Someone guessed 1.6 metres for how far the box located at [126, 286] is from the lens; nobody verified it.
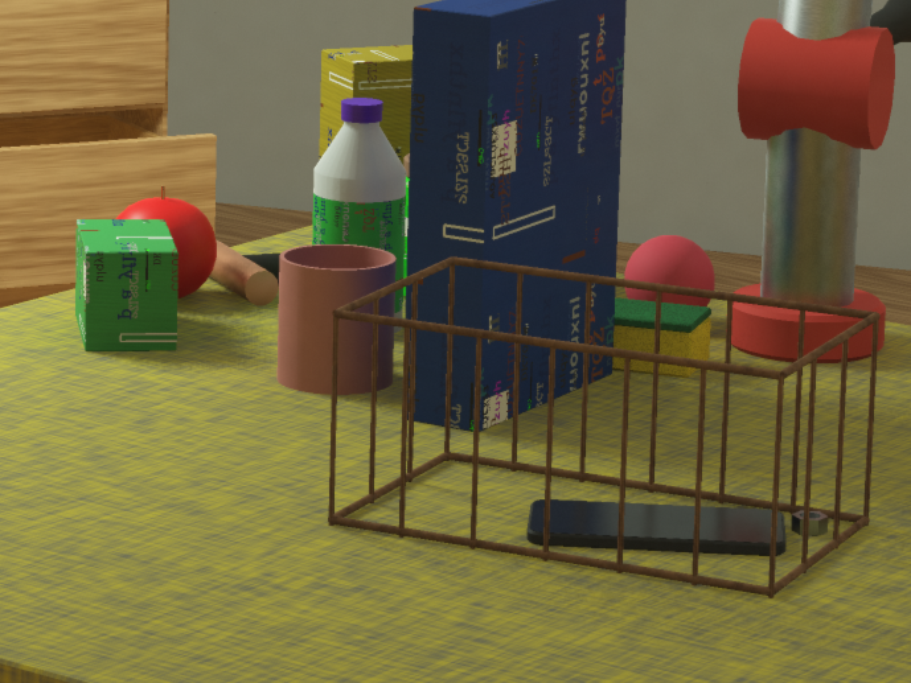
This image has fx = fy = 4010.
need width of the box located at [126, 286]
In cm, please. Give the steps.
Depth ~ 283.0 cm
Endpoints: (76, 285), (176, 285)
Size in pixels = 176 - 76 = 100 px
Physical size = depth * size in pixels / focal length = 283.0 * 100 / 4010 = 7.1 cm
